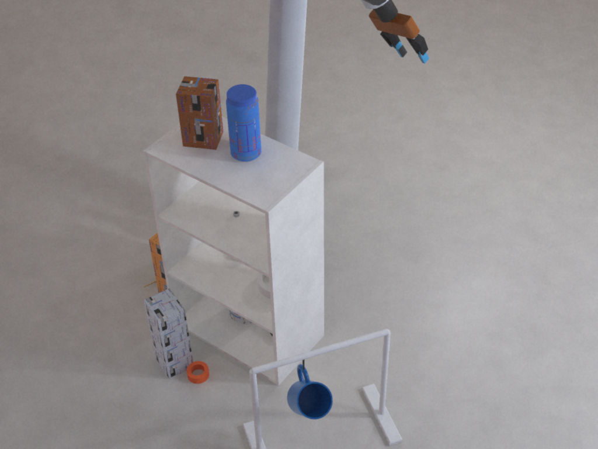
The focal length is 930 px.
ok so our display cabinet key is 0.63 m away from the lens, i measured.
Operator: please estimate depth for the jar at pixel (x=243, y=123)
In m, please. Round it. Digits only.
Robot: 1.8
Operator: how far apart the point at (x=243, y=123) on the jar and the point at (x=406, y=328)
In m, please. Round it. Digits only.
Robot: 0.7
